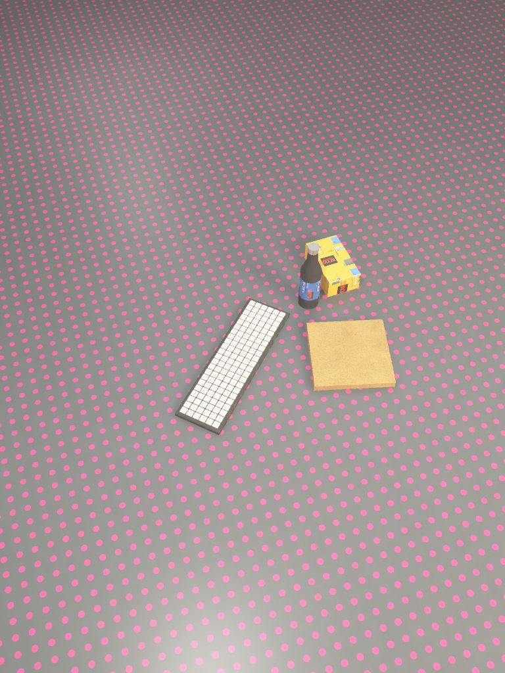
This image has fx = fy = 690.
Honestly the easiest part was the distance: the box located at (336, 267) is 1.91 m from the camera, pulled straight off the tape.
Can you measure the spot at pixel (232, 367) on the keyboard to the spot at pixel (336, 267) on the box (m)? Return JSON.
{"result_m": 0.42}

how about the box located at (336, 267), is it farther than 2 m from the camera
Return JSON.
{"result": false}

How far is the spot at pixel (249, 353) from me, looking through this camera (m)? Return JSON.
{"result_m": 1.8}

